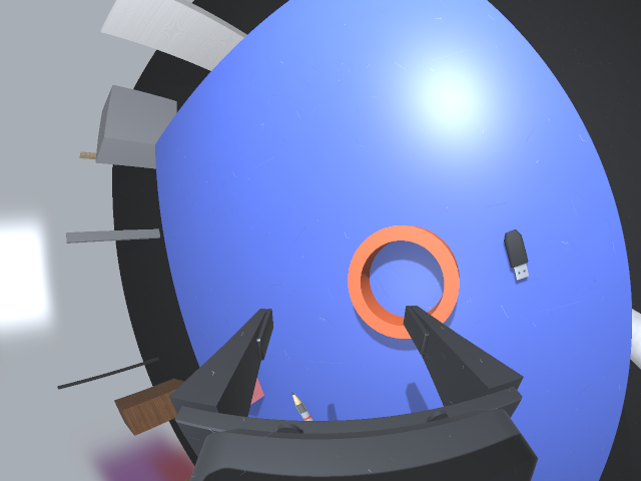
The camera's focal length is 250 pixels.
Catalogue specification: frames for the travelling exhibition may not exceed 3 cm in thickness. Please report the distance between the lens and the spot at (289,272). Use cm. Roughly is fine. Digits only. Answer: 30
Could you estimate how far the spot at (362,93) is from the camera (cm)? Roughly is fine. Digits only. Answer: 24
